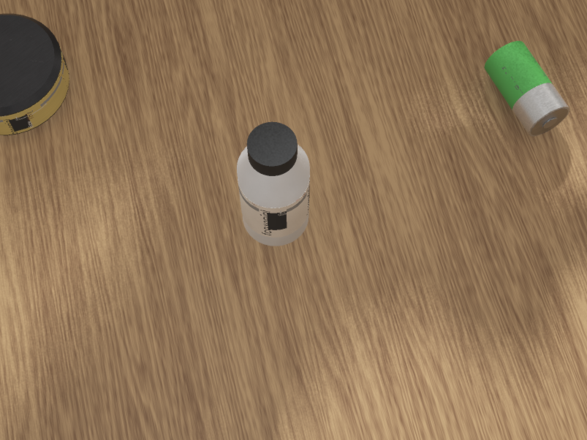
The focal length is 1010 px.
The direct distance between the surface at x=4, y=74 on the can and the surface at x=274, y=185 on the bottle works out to 8.8 inches.
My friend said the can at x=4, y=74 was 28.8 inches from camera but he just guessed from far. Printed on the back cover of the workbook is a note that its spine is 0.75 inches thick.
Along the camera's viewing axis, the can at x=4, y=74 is 27.6 inches out.
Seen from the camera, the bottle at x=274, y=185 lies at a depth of 24.1 inches.
